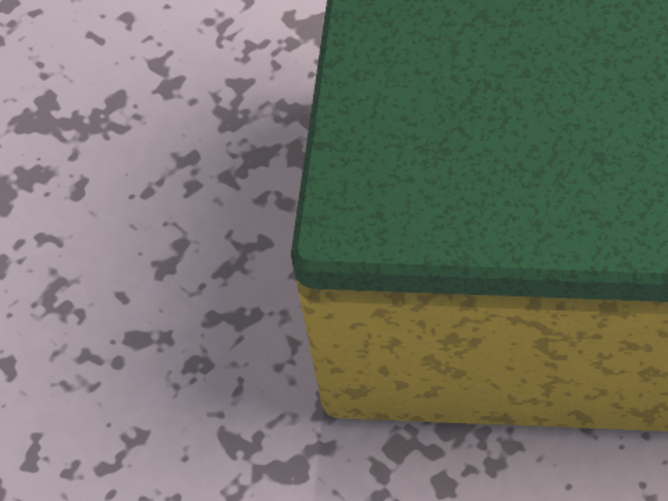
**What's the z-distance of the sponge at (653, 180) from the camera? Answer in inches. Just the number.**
13

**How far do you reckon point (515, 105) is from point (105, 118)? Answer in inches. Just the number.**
3

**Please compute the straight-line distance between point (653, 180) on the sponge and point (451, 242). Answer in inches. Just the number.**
1

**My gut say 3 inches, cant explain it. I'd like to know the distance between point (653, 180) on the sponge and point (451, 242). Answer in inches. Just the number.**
1

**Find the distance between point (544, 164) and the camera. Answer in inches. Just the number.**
13

